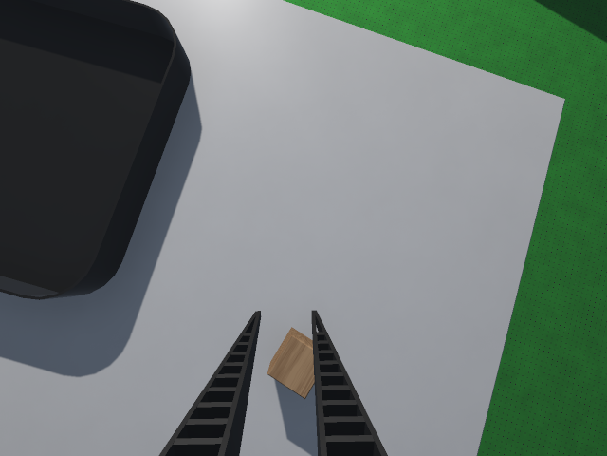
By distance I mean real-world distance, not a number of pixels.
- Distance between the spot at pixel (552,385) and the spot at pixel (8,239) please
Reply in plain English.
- The segment joining the spot at pixel (552,385) and the spot at pixel (8,239) has a length of 130.6 cm.
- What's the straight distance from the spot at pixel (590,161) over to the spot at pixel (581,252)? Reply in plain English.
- Measured in 3D, the distance from the spot at pixel (590,161) to the spot at pixel (581,252) is 31.9 cm.
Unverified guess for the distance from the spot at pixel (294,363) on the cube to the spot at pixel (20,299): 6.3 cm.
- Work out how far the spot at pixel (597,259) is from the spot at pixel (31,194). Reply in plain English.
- As the crow flies, the spot at pixel (597,259) to the spot at pixel (31,194) is 141 cm.
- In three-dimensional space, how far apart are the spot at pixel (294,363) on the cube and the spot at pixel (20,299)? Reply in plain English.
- The straight-line distance between the spot at pixel (294,363) on the cube and the spot at pixel (20,299) is 25.2 cm.
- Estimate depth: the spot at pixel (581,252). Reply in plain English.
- Seen from the camera, the spot at pixel (581,252) lies at a depth of 98.7 cm.
